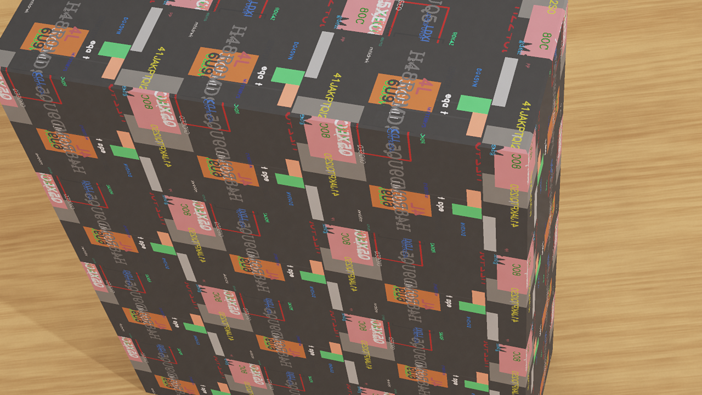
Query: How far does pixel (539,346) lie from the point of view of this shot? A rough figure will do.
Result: 46 centimeters.
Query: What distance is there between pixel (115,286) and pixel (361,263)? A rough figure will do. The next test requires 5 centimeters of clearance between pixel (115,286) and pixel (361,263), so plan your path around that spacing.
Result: 11 centimeters.
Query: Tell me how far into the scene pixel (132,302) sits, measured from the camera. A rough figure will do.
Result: 47 centimeters.
